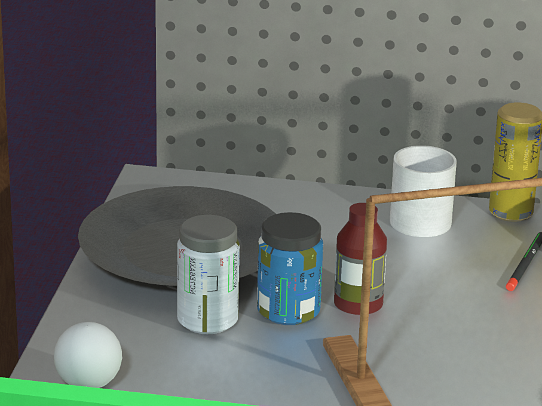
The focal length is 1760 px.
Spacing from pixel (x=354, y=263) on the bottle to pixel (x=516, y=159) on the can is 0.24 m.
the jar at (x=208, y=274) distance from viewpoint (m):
1.48
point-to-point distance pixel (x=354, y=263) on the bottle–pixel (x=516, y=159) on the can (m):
0.24
